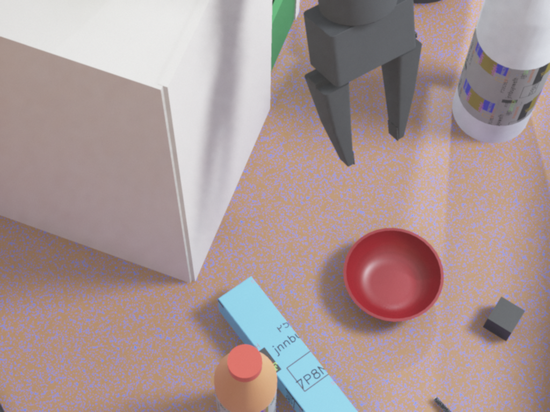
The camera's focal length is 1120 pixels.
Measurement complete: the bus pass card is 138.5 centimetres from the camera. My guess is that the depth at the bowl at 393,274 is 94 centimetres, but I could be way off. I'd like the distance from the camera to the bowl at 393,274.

About 118.9 centimetres from the camera.

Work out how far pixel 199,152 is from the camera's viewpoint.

About 100.1 centimetres.

